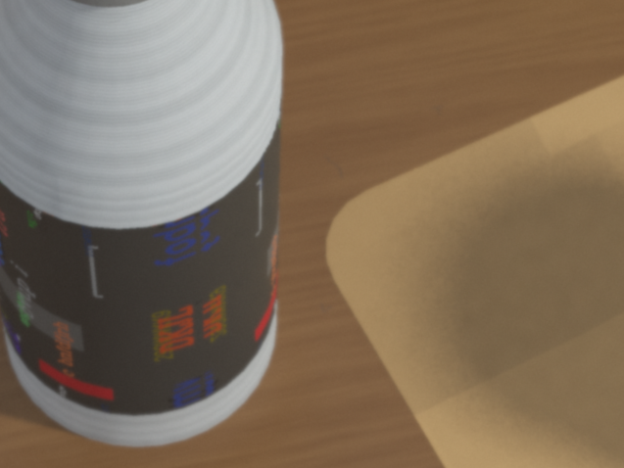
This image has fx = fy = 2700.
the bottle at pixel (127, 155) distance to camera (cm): 46
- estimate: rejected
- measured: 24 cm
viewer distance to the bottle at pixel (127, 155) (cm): 24
